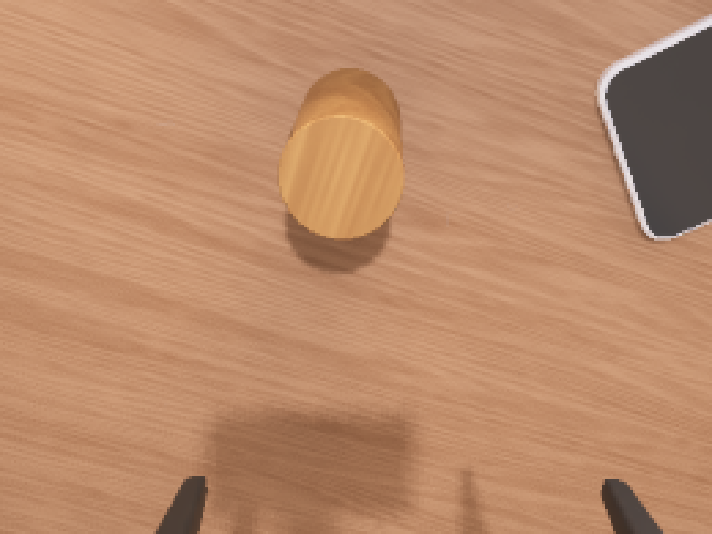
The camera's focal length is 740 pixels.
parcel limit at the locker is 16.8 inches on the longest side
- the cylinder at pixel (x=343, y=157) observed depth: 9.4 inches
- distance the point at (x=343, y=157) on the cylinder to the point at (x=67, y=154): 5.6 inches
